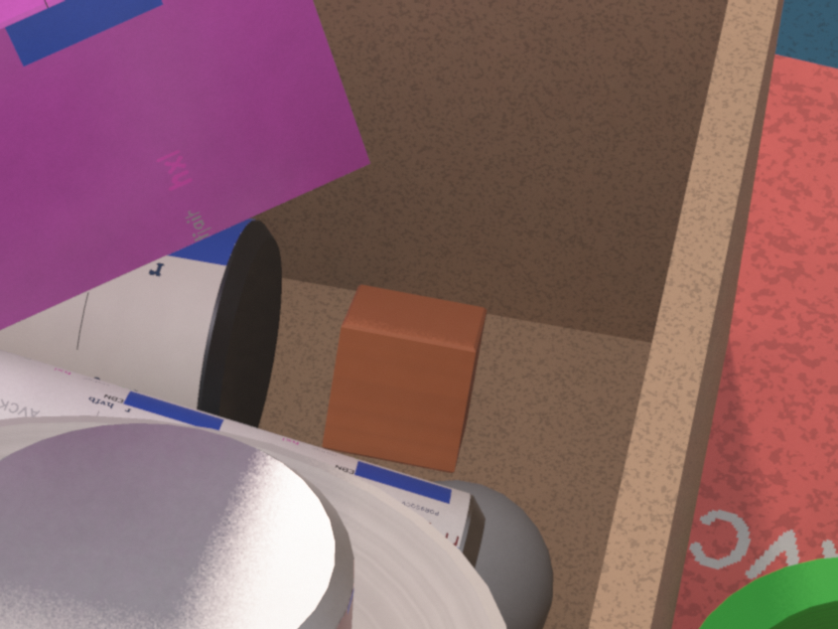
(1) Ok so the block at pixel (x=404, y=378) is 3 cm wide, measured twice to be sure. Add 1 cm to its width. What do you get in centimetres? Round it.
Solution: 4 cm.
